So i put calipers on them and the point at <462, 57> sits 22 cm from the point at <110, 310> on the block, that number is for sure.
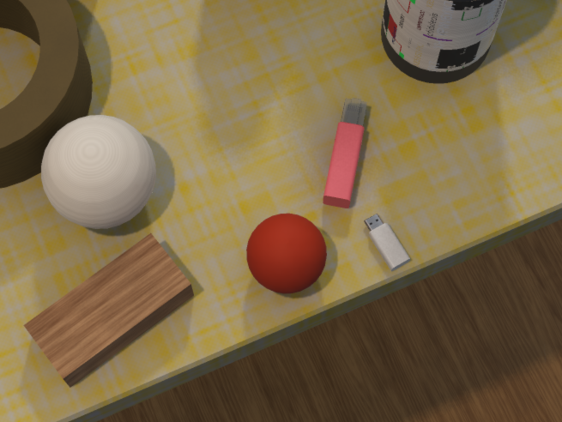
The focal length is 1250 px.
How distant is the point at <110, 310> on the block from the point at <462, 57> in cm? 22 cm
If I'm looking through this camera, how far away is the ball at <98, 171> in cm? 59.5 cm
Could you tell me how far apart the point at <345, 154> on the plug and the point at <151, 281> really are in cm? 11.9 cm
